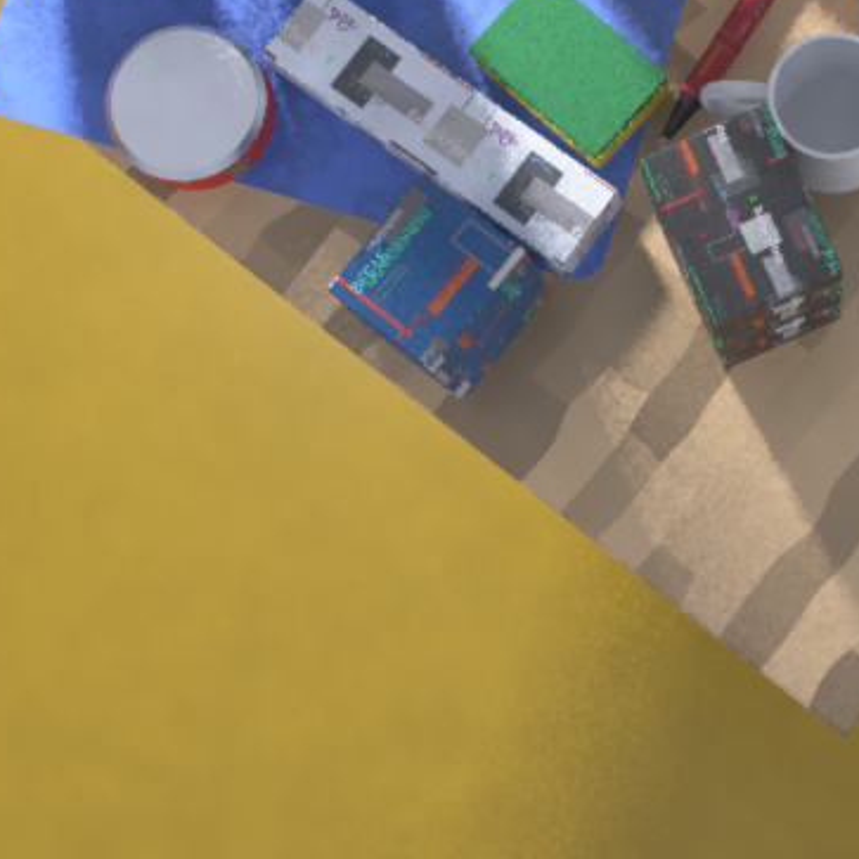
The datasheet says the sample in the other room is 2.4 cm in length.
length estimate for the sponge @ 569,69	10 cm
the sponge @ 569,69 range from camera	145 cm
